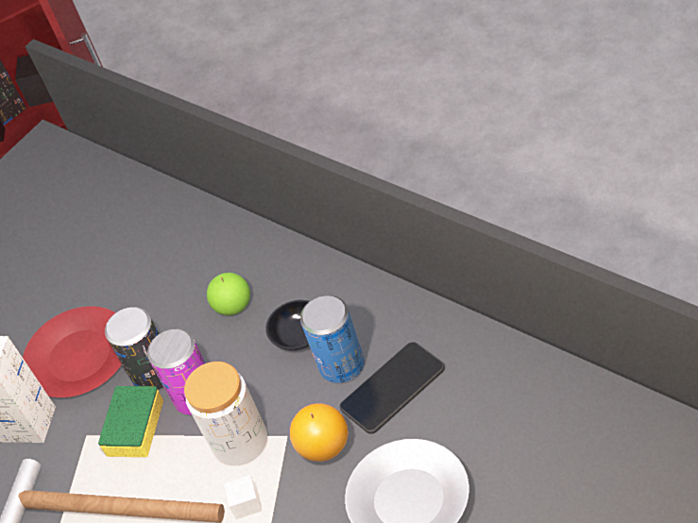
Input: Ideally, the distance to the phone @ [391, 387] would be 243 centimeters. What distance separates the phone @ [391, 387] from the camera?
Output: 178 centimeters
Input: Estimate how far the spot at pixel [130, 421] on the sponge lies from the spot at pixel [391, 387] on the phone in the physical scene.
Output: 36 centimeters
